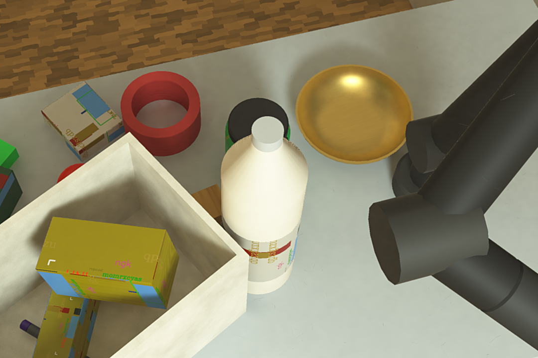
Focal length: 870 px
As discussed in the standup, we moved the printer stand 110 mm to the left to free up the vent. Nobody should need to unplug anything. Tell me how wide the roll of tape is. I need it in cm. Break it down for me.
Depth ≈ 112.6 cm
Endpoints: (122, 115), (200, 111)
Size in pixels = √((200 − 122)² + (115 − 111)²) = 78 px
True size = depth × size in pixels ÷ focal length = 112.6 × 78 ÷ 870 = 10.1 cm
